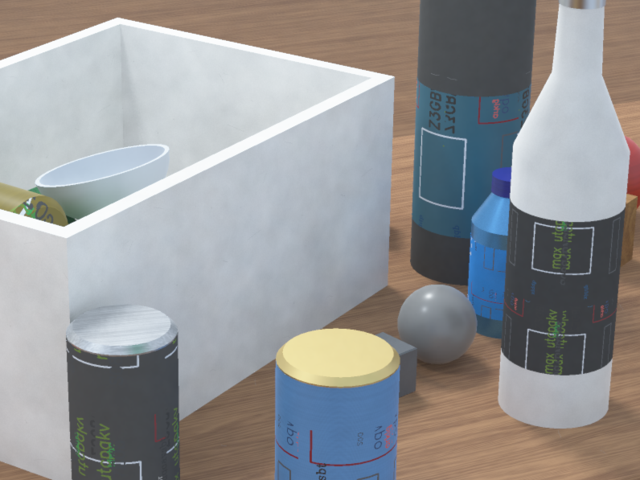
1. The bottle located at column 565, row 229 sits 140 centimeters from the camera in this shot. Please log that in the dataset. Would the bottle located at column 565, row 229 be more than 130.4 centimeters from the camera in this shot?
yes
